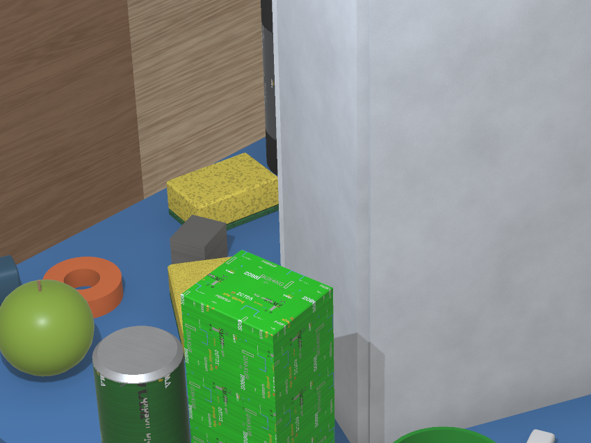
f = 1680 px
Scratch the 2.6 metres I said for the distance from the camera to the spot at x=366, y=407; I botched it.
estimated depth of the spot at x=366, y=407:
1.269 metres.
